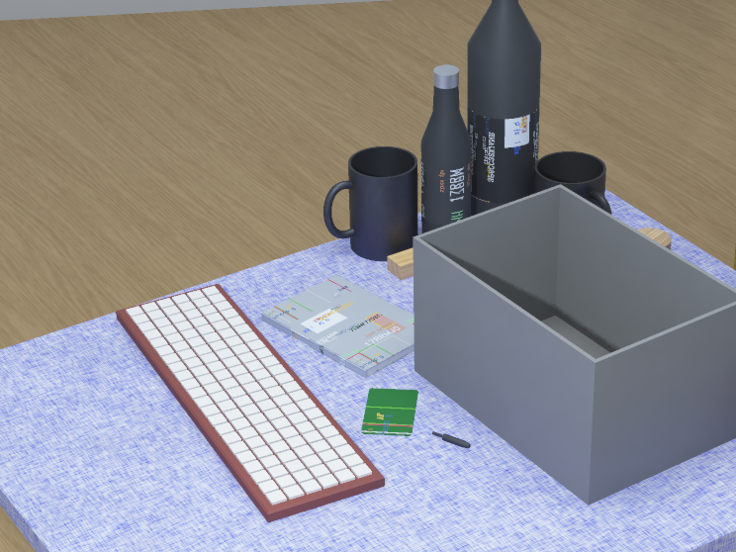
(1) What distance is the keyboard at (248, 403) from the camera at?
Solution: 210 centimeters
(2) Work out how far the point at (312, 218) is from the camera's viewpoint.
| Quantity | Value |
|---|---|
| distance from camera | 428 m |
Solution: Roughly 428 centimeters. The 428 m figure must have the wrong number or unit.
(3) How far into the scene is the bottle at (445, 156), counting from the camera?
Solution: 233 centimeters
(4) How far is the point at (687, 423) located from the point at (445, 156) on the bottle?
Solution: 50 centimeters
